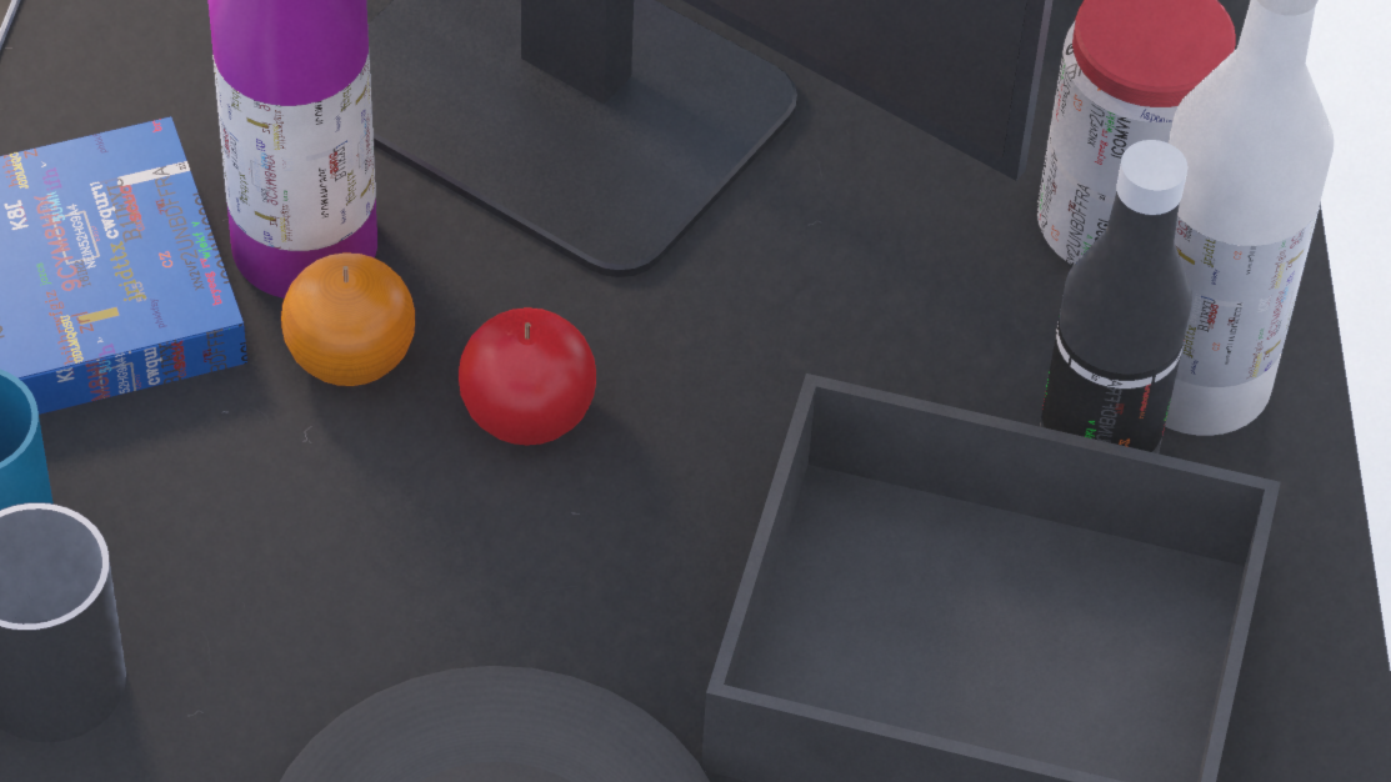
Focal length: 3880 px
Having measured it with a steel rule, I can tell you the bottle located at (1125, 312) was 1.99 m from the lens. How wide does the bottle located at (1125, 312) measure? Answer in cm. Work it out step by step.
Distance from the camera ≈ 199.0 cm (as stated)
Edge pixels: (1067, 277), (1191, 304)
Size in the image = √((1191 - 1067)² + (304 - 277)²) = 127 px
Real size = distance from the camera × size in the image / focal length = 199.0 × 127 / 3880 = 6.5 cm
